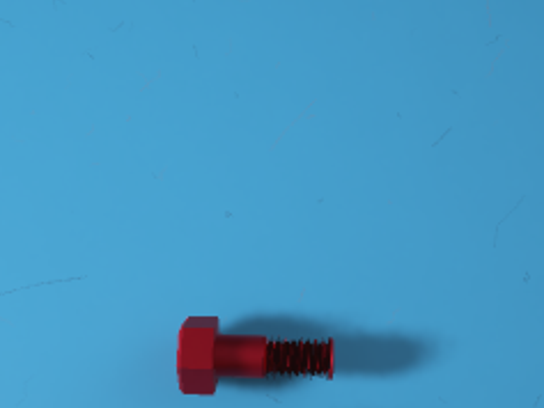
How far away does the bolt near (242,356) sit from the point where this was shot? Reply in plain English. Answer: Around 124 millimeters.
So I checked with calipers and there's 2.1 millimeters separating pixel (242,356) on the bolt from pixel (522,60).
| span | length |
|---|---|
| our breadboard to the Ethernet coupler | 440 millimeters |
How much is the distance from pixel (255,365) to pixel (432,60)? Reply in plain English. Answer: About 78 millimeters.
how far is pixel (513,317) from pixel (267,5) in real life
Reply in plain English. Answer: The distance is about 86 millimeters.
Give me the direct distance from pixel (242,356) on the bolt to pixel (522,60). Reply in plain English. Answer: That 2.1 millimeters doesn't fit this picture. I'd estimate 88 millimeters.
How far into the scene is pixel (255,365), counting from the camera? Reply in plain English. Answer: Approximately 124 millimeters.
